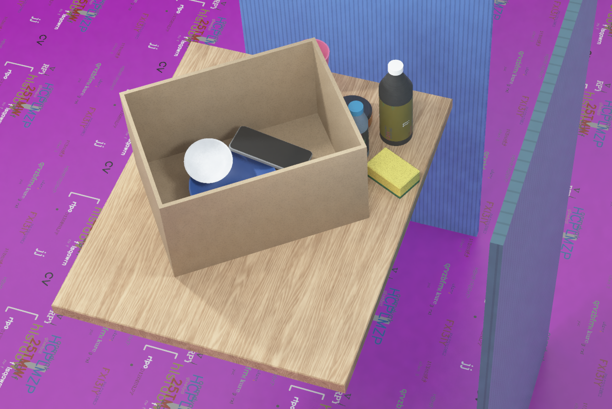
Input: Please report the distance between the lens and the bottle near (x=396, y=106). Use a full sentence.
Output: The scene depth at the bottle near (x=396, y=106) is 2.86 metres.
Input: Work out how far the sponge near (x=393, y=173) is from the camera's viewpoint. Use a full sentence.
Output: The sponge near (x=393, y=173) has a depth from the camera of 2.87 metres.
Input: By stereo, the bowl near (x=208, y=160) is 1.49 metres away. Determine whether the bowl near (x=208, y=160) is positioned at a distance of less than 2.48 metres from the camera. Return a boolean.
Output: True
